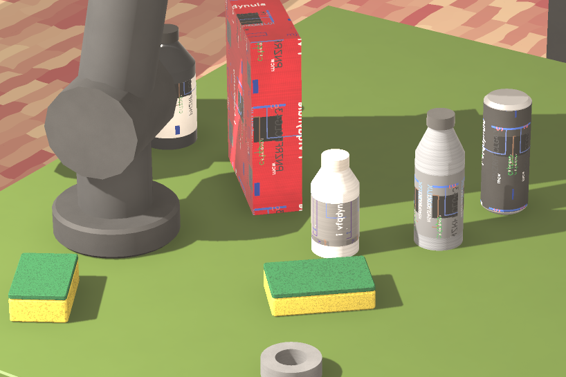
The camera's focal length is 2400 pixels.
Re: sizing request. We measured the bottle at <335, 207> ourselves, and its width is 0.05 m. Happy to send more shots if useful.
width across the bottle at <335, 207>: 0.05 m.
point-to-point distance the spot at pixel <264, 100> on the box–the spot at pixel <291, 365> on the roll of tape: 0.38 m.
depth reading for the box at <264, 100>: 2.57 m.
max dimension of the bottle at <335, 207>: 0.12 m.
